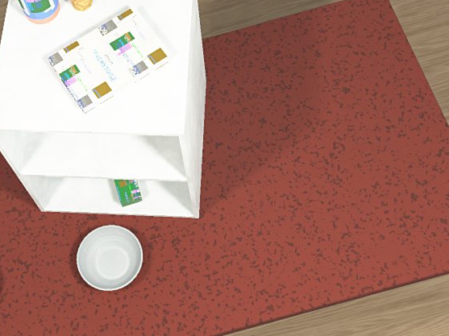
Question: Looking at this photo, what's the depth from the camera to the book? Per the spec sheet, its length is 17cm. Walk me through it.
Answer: Physical span ~ 17.0 cm, as given
Edge pixels: (66, 85), (153, 32)
Apparent span = sqrt((153 - 66)**2 + (85 - 32)**2) = 102 px
Focal length ~ 830 px
Distance from the camera = focal length * physical span / apparent span = 830 * 17.0 / 102 = 138.3 cm
